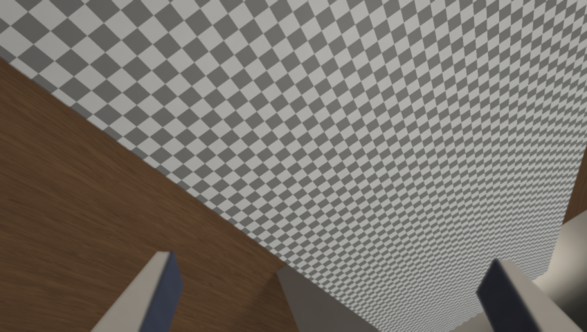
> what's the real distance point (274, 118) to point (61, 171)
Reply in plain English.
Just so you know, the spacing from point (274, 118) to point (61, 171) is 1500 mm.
The direct distance between point (274, 118) and point (61, 171) works out to 1500 mm.
